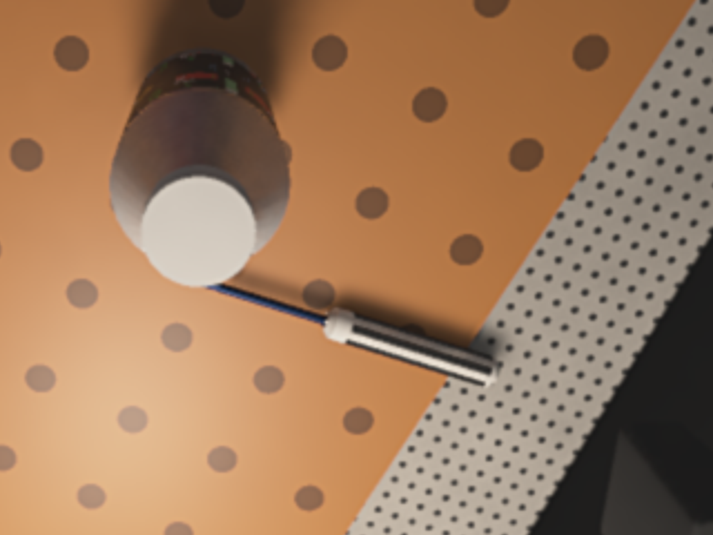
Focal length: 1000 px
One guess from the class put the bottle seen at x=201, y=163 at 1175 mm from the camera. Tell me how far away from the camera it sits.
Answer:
The depth at the bottle seen at x=201, y=163 is 270 mm.
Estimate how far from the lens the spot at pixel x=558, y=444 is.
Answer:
Relative to the camera, the spot at pixel x=558, y=444 sits at a depth of 477 mm.
